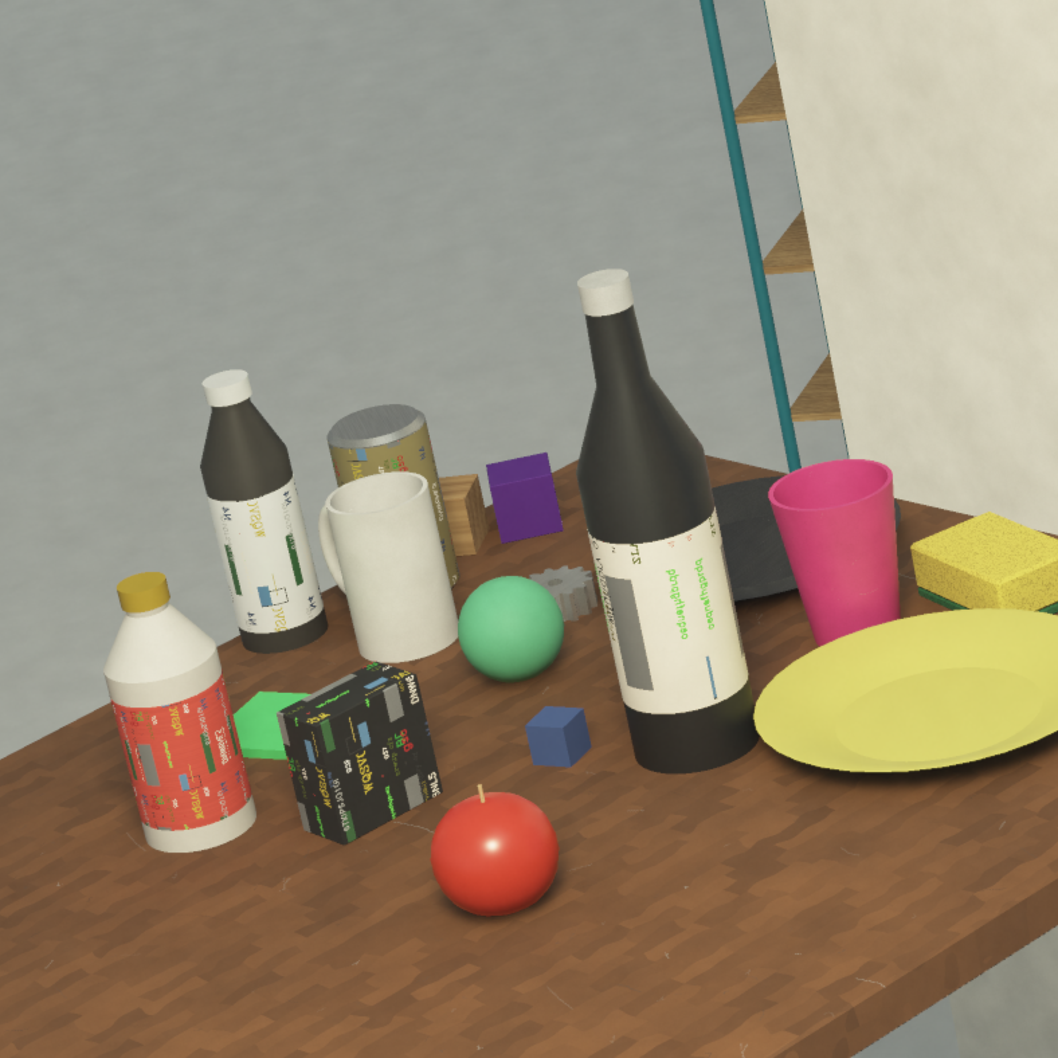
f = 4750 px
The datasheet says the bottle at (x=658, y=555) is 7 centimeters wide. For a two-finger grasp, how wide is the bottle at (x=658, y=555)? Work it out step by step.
Physical size = 7.0 cm, as given
So the width is 7.0 cm.
